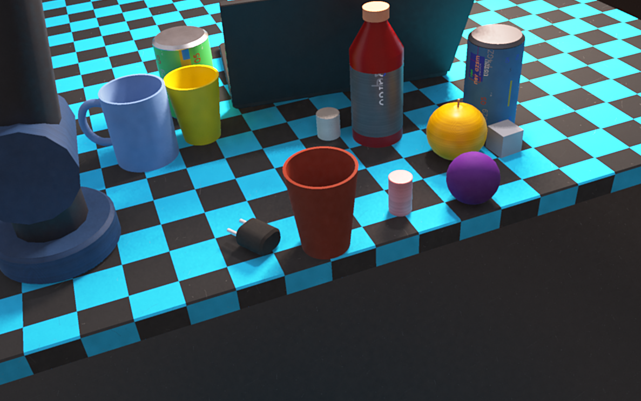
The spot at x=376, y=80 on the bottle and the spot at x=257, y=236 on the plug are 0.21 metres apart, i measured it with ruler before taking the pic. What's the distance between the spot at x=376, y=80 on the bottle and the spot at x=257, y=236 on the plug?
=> 0.21 metres
